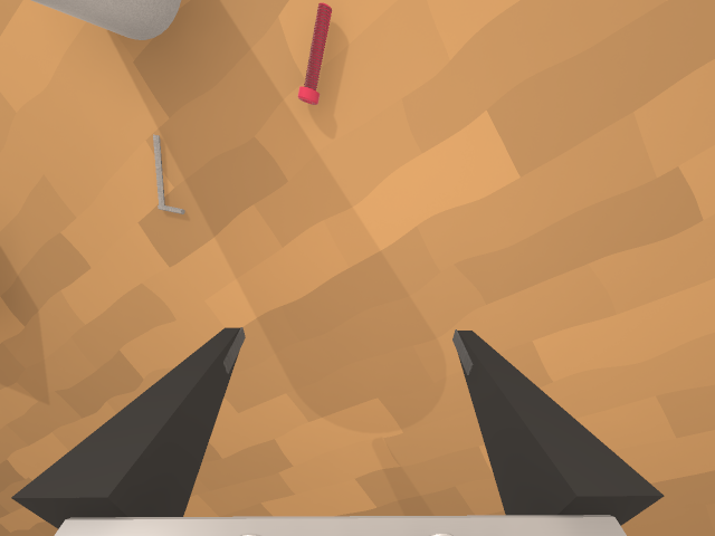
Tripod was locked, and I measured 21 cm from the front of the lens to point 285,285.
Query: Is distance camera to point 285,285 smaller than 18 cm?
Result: no
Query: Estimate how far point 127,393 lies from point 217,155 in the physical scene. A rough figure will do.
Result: about 27 cm
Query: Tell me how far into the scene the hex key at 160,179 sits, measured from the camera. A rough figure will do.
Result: about 20 cm
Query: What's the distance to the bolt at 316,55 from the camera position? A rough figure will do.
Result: about 15 cm
